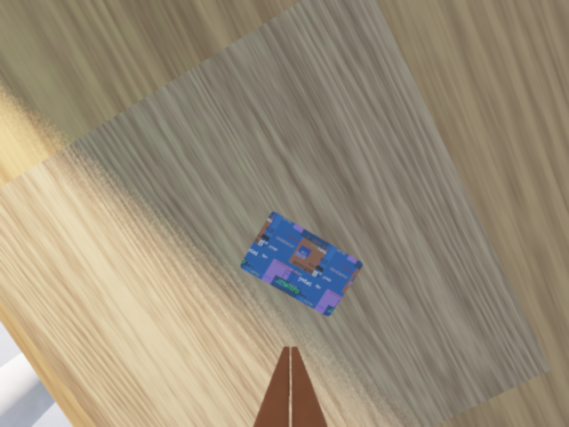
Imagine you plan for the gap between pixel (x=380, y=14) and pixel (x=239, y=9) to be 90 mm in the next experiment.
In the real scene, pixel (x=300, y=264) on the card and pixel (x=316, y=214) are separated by 42 mm, point to point.
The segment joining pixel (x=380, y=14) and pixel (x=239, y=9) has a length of 101 mm.
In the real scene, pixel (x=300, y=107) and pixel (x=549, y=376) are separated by 311 mm, point to point.
